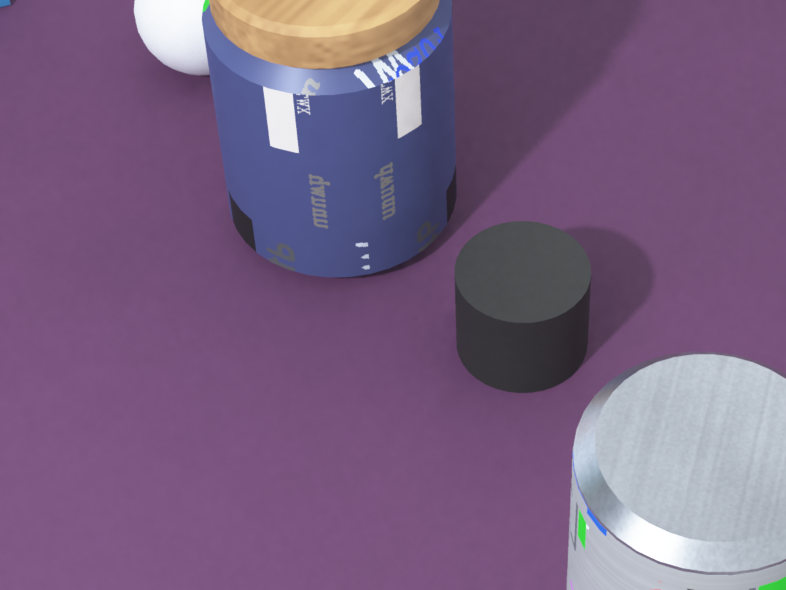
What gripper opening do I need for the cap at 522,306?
Just about 3.7 cm.
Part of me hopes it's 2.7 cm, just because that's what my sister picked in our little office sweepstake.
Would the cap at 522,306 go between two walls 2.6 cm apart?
No
